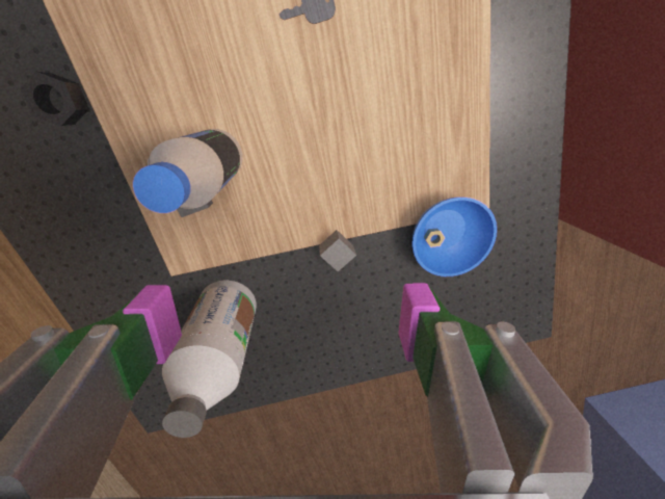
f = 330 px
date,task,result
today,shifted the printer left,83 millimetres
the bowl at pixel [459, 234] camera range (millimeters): 391
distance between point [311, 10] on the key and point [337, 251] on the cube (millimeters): 226
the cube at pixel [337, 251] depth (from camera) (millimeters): 360
